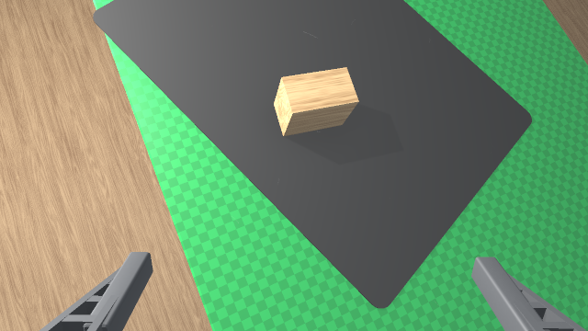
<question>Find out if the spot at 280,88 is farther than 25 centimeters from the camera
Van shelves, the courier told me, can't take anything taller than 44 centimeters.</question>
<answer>Yep.</answer>
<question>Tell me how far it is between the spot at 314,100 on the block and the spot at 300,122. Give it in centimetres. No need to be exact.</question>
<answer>3 centimeters.</answer>
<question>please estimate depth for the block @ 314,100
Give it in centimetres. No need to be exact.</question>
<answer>38 centimeters.</answer>
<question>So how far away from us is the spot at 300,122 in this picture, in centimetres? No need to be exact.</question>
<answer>40 centimeters.</answer>
